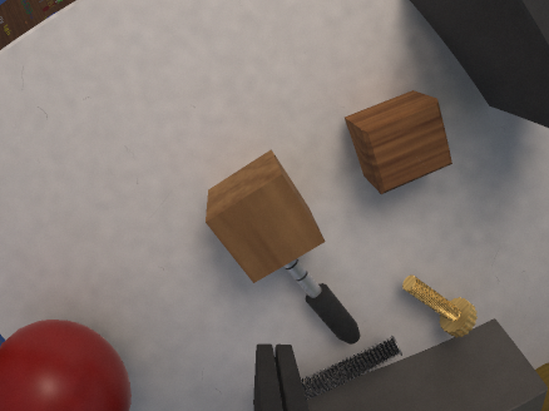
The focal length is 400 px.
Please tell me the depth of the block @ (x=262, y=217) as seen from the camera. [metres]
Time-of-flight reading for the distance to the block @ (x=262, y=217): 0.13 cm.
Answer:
About 0.13 metres, going by the photo. Is 0.13 cm a typo?
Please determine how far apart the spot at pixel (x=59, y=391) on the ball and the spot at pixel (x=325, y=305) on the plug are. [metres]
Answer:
0.11 metres.
